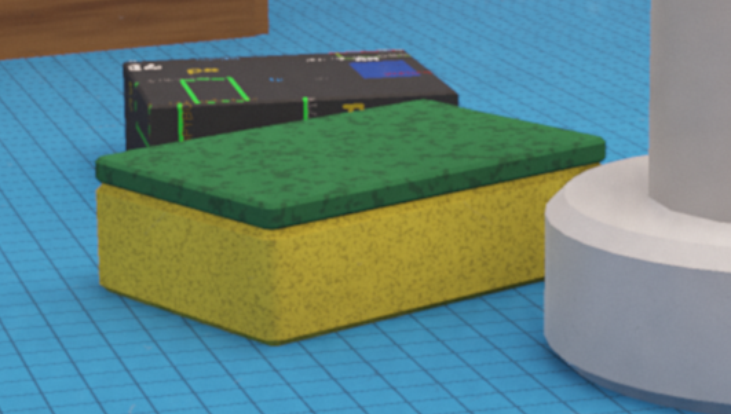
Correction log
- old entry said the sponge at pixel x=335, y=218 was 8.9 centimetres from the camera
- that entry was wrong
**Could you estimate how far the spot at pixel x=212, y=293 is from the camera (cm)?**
57.1

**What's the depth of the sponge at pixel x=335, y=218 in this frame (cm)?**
56.5

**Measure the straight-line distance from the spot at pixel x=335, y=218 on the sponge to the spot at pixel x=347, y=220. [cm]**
0.3

